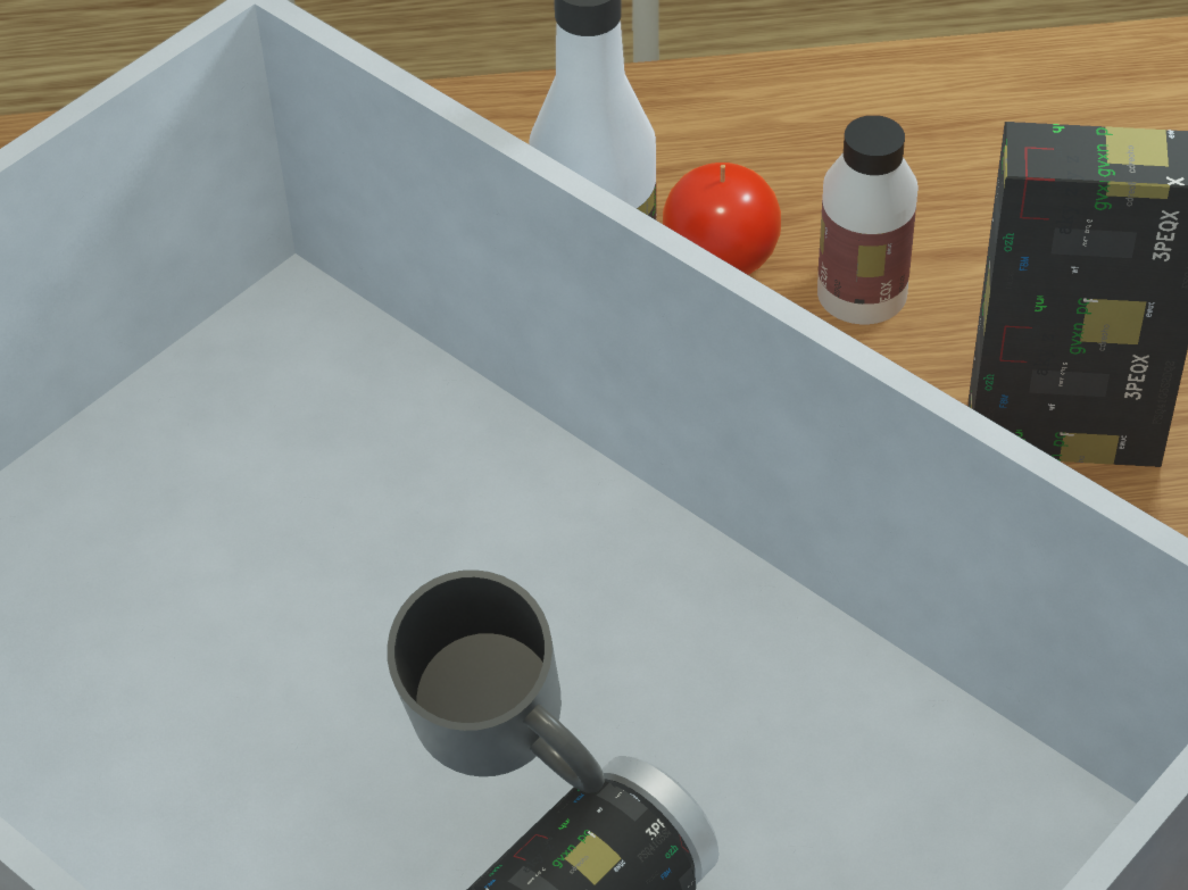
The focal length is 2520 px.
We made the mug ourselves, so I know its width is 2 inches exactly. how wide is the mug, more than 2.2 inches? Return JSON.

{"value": false}

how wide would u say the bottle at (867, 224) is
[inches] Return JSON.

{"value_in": 1.5}

